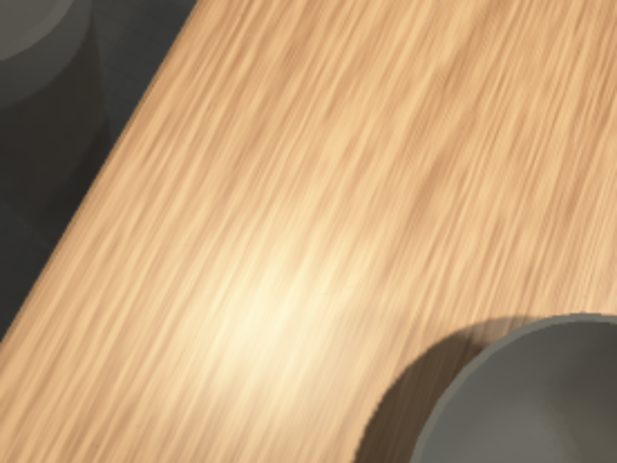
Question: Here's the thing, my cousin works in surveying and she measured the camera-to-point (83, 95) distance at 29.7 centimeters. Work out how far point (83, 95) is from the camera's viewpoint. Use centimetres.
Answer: 29.7 centimeters

